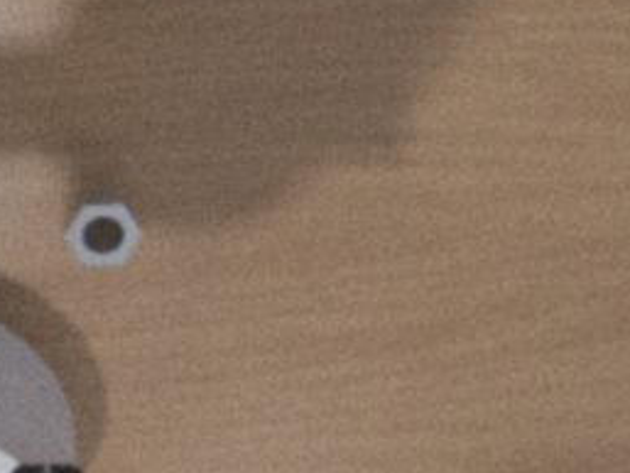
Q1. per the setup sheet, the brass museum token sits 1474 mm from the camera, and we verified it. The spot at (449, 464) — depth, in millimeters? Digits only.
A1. 285

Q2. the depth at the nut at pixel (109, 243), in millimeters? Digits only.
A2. 199

